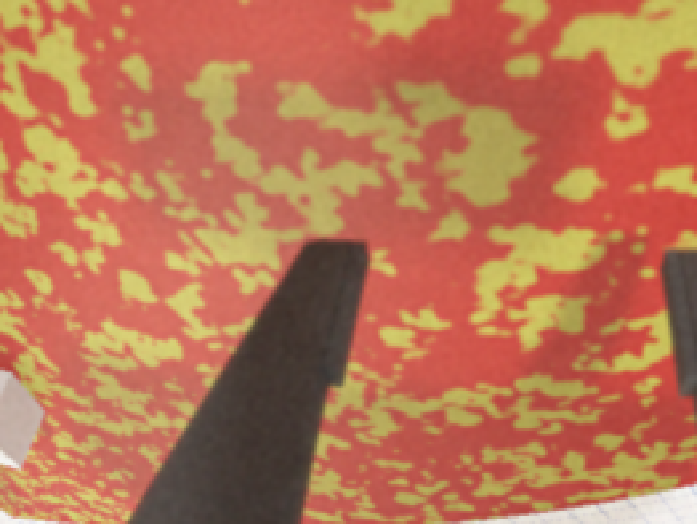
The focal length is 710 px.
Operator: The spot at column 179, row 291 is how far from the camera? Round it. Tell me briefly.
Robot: The spot at column 179, row 291 has a depth from the camera of 14 cm.
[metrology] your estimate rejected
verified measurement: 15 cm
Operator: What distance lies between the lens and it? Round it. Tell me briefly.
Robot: The camera sees the spot at column 179, row 291 at a depth of 15 cm.
